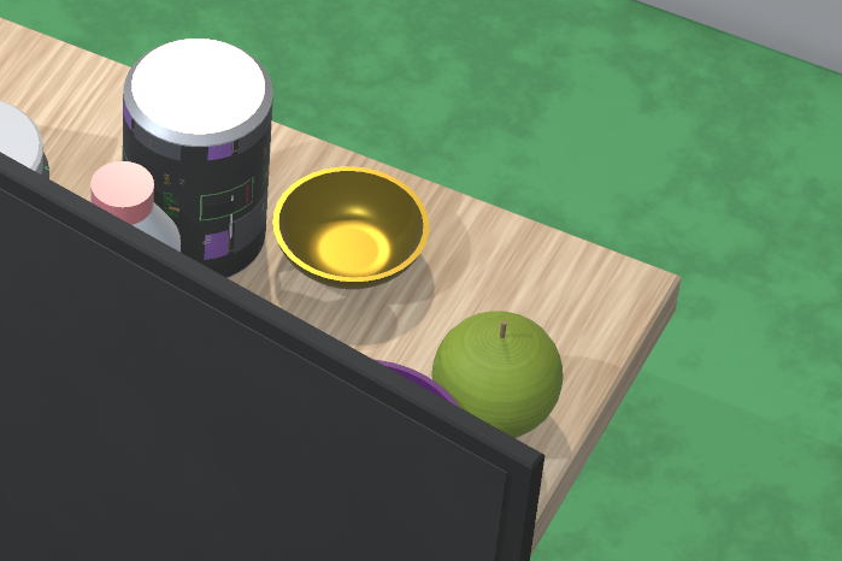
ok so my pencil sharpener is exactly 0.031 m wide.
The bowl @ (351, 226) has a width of 0.08 m.
